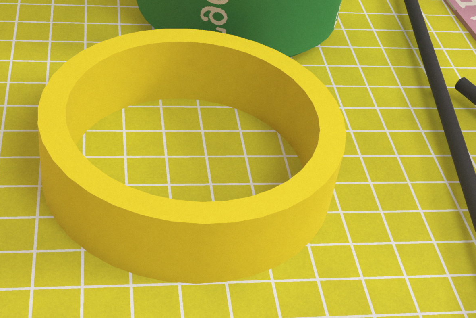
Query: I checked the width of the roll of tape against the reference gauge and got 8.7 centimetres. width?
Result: 8.7 centimetres
